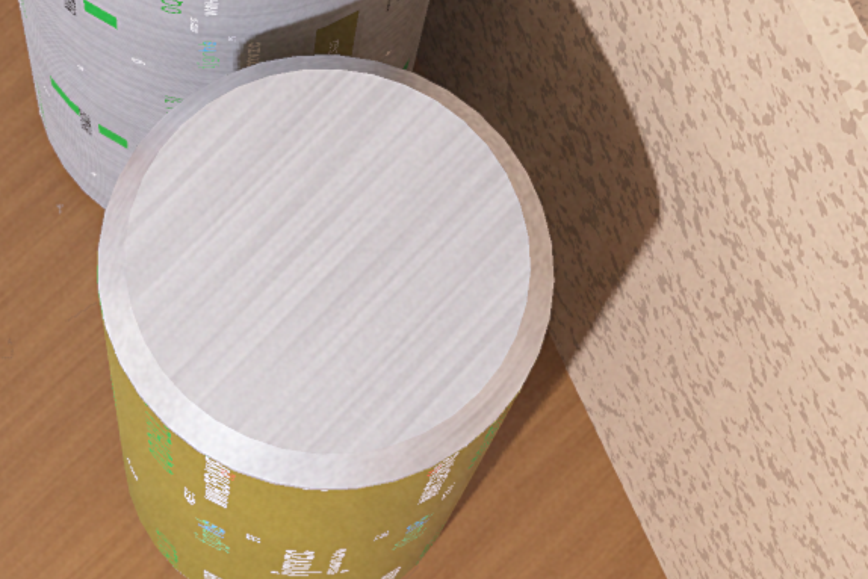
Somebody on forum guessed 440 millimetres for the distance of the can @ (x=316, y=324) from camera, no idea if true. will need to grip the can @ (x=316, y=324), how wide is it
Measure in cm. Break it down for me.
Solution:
Depth ≈ 30.5 cm
Opposite edges: (105, 216), (494, 434)
Size in the image = √((494 - 105)² + (434 - 216)²) = 446 px
Focal length ≈ 2130 px
Real size = depth · size in the image / focal length = 30.5 · 446 / 2130 = 6.4 cm
